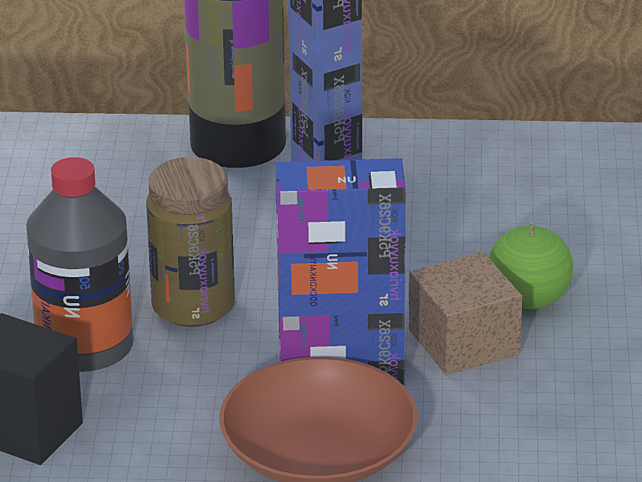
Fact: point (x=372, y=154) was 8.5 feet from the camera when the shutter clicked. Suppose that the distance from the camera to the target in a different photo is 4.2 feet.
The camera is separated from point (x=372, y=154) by 8.5 feet.
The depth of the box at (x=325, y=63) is 8 feet.
